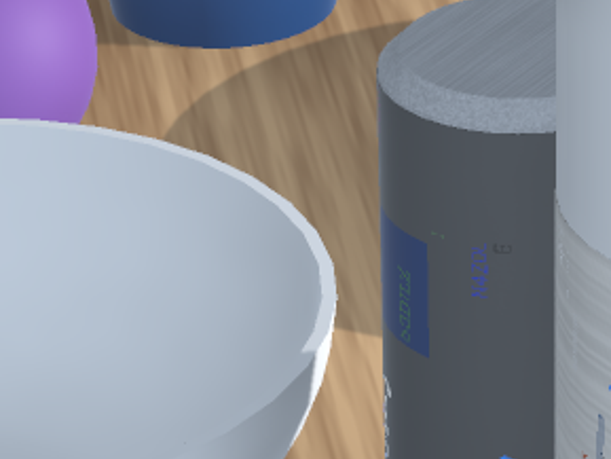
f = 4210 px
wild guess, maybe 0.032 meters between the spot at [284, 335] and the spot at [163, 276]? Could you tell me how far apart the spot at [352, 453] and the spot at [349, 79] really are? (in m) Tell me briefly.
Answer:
0.186 meters
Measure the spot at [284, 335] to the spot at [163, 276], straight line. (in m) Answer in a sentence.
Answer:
They're about 0.045 meters apart.
